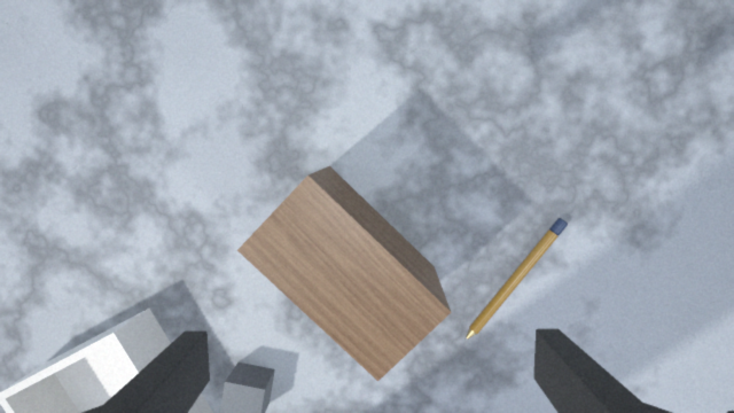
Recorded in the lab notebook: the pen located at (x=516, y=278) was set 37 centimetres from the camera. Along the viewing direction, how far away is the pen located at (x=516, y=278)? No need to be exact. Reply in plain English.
37 centimetres, as you mentioned.
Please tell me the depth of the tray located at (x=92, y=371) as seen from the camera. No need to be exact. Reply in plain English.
The camera is 41 centimetres from the tray located at (x=92, y=371).
